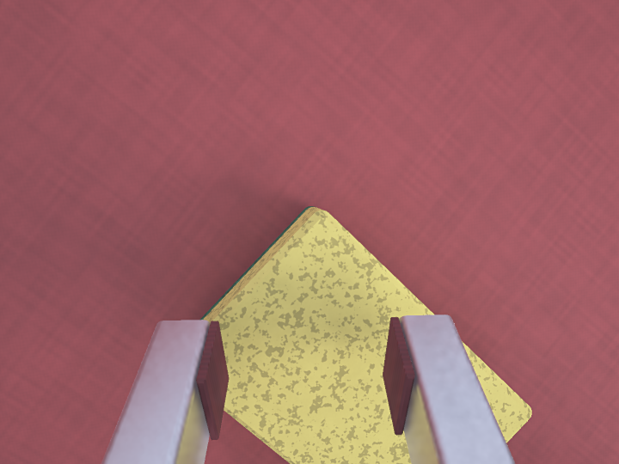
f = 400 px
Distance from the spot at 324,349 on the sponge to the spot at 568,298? around 103 mm
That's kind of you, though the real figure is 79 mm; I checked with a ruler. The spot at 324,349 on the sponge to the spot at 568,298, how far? 79 mm
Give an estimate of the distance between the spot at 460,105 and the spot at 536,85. around 22 mm
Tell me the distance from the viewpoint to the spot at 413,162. around 109 mm
